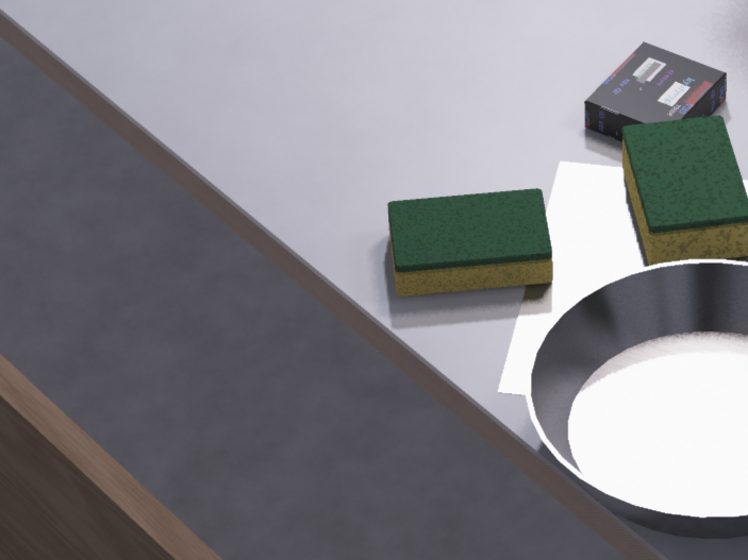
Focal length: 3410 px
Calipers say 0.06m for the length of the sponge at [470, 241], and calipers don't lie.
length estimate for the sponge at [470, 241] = 0.06m
